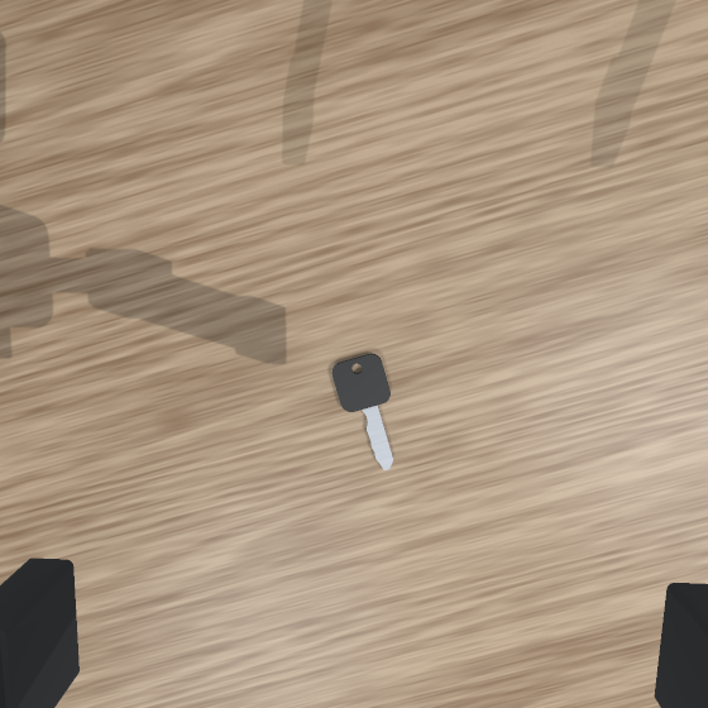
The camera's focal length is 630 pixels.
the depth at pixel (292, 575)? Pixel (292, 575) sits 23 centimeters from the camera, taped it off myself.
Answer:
23 centimeters
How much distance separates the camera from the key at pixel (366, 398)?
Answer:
21.9 centimeters
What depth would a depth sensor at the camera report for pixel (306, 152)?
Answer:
21.2 centimeters
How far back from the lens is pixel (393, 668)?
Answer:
23.4 centimeters
